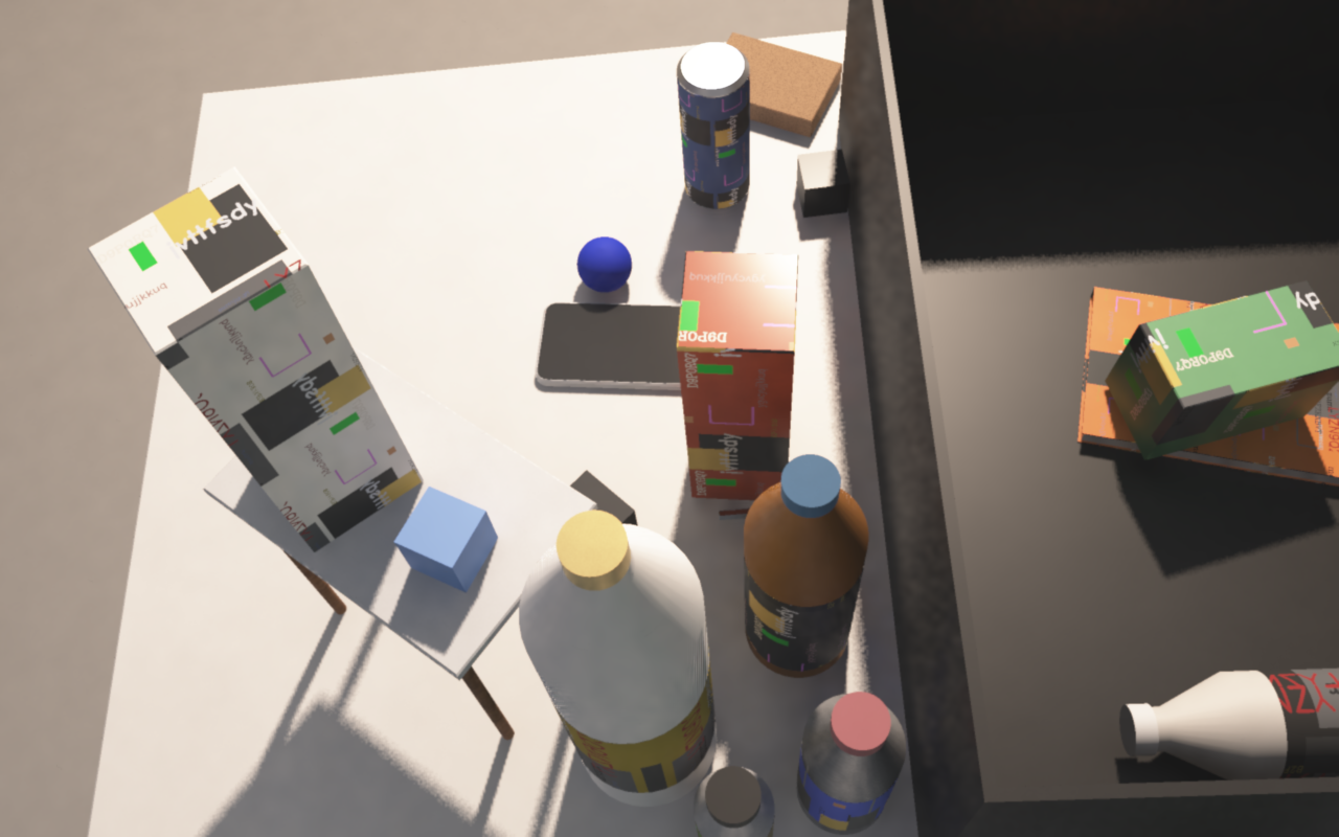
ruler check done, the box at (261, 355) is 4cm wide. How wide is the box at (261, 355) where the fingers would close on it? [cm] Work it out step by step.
True size = 4.0 cm (from the question)
No estimate is needed, so the answer is 4.0 cm.
